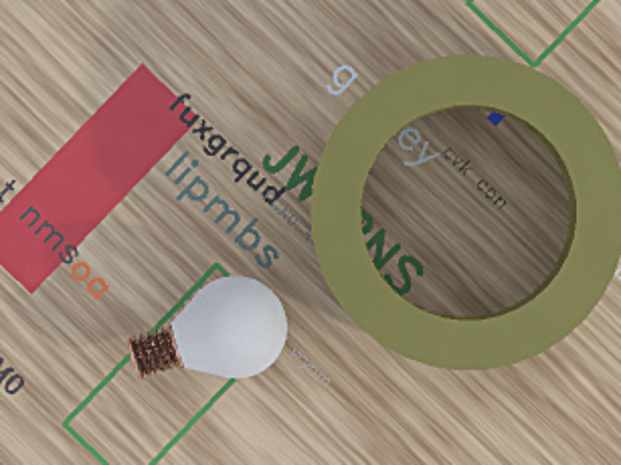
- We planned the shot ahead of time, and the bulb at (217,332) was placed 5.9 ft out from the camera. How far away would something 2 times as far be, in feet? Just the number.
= 11.8
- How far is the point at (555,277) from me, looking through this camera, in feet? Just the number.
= 5.8
